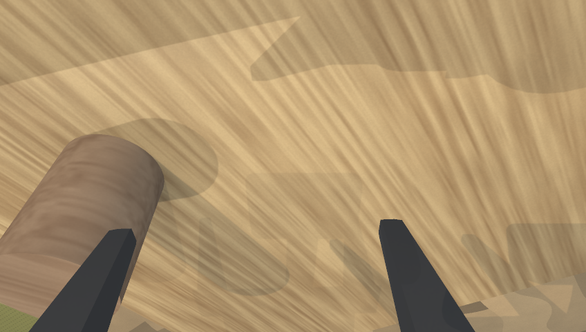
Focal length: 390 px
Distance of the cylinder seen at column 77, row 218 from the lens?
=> roughly 13 centimeters
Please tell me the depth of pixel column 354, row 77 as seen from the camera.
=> roughly 14.1 centimeters
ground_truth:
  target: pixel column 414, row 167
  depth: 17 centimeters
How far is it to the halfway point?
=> 8.5 centimeters
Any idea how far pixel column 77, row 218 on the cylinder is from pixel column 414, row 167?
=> roughly 13.2 centimeters
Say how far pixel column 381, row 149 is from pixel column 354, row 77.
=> roughly 3.7 centimeters
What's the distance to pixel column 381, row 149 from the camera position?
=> roughly 16.3 centimeters
